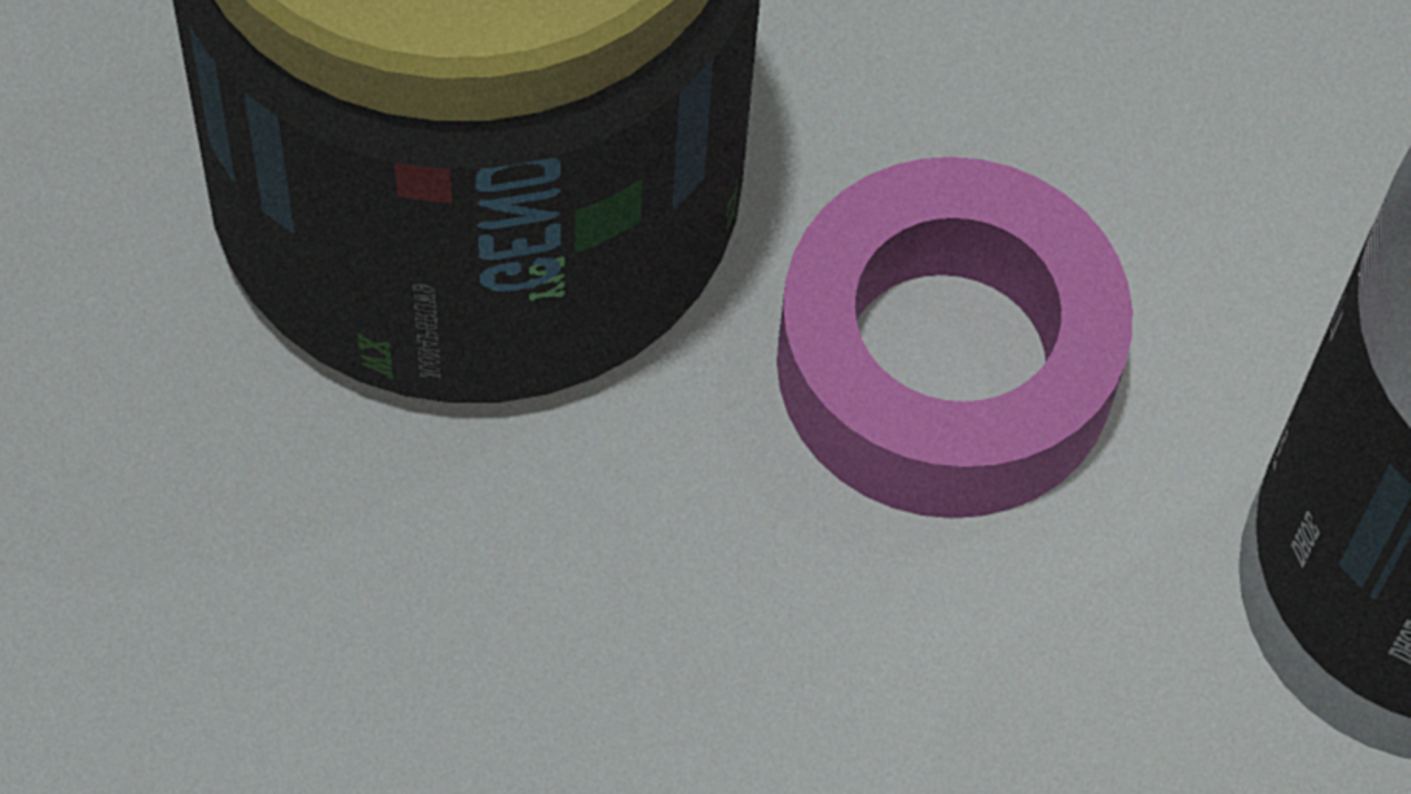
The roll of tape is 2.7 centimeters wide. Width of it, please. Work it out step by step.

True span = 2.7 cm (as stated)
Answer: 2.7 cm
